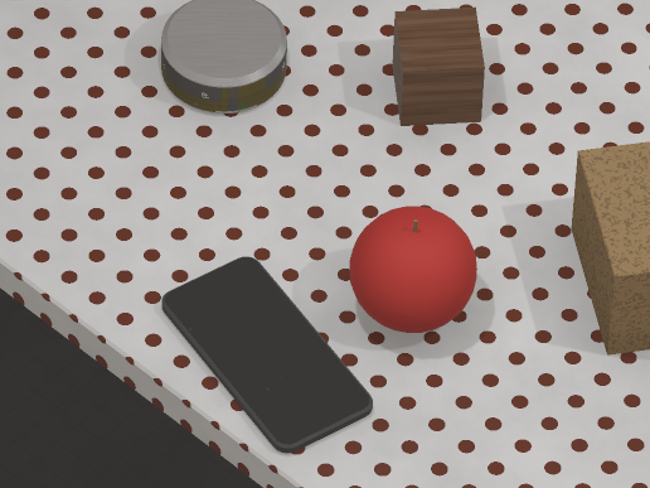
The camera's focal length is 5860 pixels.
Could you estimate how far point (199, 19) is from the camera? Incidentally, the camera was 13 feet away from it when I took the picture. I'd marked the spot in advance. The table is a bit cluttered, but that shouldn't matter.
Using the given value, 13 feet.
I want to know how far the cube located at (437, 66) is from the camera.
The camera is 12.8 feet from the cube located at (437, 66).
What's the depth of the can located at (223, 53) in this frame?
The camera is 12.9 feet from the can located at (223, 53).
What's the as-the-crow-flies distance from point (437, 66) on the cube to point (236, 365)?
I get 0.9 feet.
